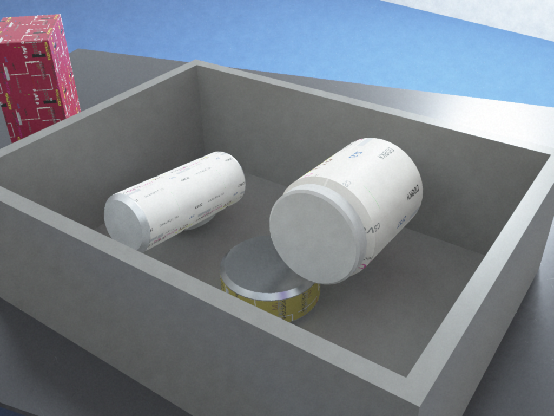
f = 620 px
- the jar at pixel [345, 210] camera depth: 43.6 cm
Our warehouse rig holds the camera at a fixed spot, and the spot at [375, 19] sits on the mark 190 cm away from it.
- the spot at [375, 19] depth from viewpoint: 190 cm
